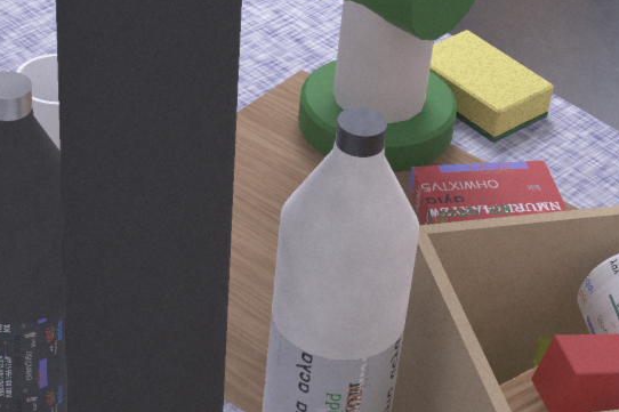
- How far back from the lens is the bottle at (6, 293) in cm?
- Somewhere near 110.5 centimeters.
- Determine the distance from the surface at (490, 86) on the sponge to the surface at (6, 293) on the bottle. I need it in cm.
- I'd say 62.4 centimeters.
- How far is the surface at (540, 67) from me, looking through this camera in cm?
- Maybe 291.3 centimeters.
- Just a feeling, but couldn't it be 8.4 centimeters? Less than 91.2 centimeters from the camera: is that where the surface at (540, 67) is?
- No
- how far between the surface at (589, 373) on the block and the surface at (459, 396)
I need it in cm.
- About 8.5 centimeters apart.
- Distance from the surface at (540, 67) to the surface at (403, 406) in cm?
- About 171.9 centimeters, straight-line.
